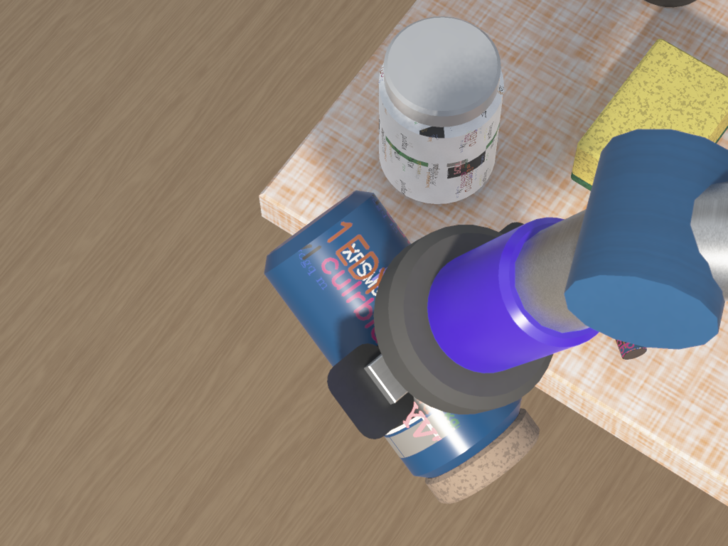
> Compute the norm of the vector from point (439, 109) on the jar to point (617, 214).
304 mm
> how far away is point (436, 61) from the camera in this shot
886 mm
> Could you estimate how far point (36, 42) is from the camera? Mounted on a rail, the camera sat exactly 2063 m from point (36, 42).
That 2063 m doesn't fit this picture. I'd estimate 2063 mm.
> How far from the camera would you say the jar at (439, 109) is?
874 mm
